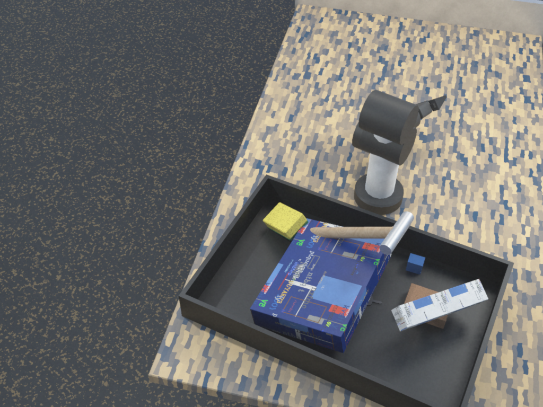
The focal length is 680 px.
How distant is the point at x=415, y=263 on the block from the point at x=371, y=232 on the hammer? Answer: 0.16 metres.
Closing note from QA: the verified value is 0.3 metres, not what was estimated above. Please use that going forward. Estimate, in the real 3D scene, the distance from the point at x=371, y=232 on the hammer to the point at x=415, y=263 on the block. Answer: 0.3 metres.
